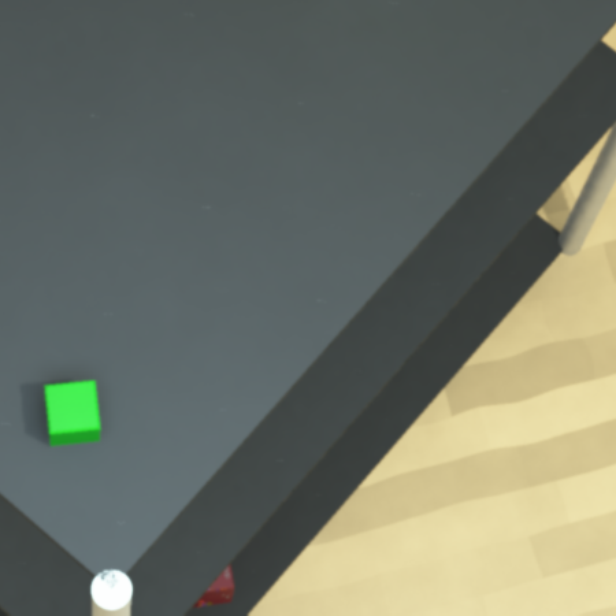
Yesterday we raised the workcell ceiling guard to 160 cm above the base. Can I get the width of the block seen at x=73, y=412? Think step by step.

Depth ≈ 103.8 cm
Edge pixels: (47, 415), (97, 410)
Span in pixels = √((97 − 47)² + (415 − 410)²) = 50 px
Focal length ≈ 2660 px
Real span = depth × span in pixels / focal length = 103.8 × 50 / 2660 = 2.0 cm
